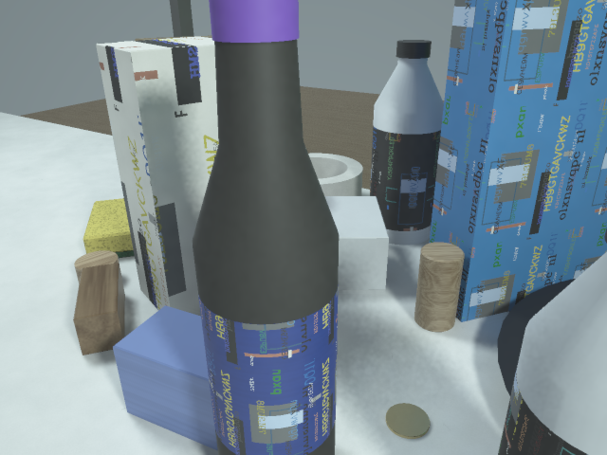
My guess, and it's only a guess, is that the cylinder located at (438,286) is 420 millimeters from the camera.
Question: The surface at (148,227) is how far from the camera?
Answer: 356 millimeters.

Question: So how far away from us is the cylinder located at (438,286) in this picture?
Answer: 349 millimeters.

